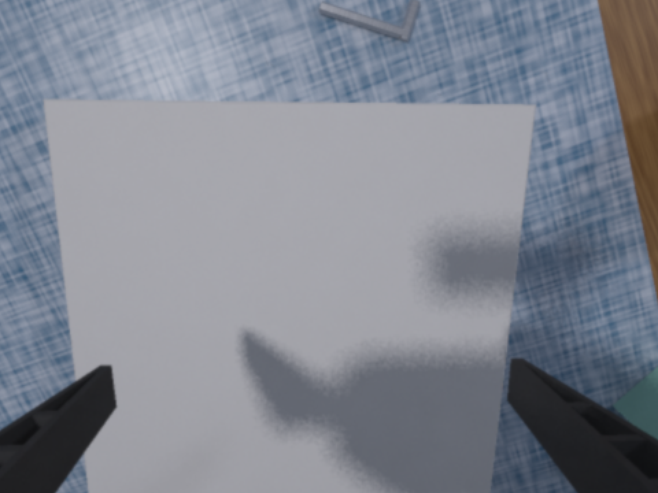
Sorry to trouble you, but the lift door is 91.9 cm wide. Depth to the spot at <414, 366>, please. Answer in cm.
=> 21.4 cm
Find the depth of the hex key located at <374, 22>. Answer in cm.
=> 20.5 cm
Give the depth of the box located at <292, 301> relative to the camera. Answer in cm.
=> 20.7 cm
